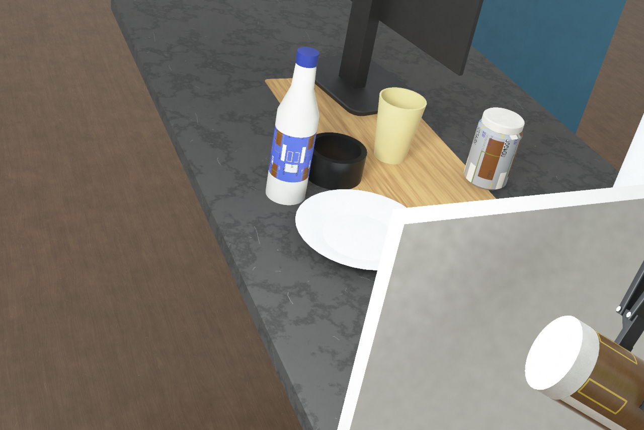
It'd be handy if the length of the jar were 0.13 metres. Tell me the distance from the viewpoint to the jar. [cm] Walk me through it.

True span ≈ 13.3 cm
Opposite edges: (480, 188), (507, 109)
Apparent span = sqrt((507 - 480)^2 + (188 - 109)^2) = 83 px
Focal length ≈ 830 px
Distance from the camera = focal length * true span / apparent span = 830 * 13.3 / 83 = 133.0 cm
